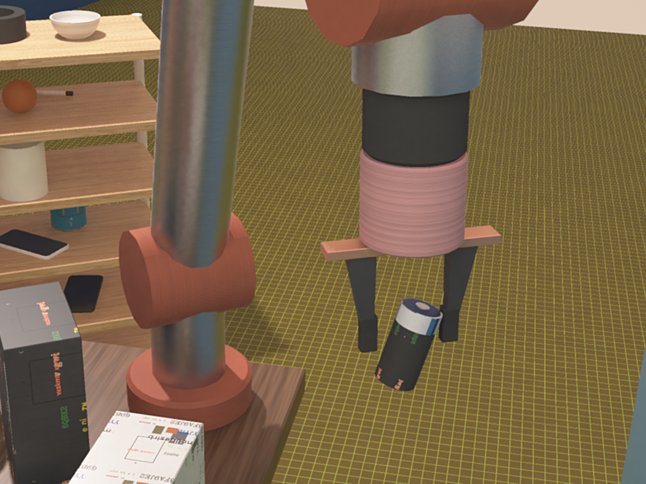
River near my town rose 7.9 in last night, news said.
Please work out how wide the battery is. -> ~1 in.
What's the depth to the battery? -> ~24.6 in.
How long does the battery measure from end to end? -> ~2.2 in.
